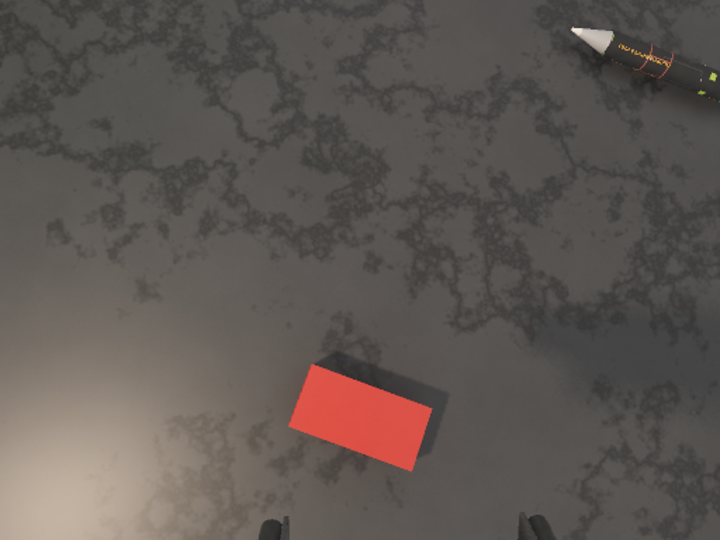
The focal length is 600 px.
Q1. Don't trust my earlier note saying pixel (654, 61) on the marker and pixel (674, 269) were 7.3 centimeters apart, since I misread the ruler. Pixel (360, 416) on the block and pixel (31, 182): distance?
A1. 19.3 centimeters

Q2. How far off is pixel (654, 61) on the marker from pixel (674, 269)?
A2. 11.3 centimeters

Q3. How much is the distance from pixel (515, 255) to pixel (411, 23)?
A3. 13.8 centimeters

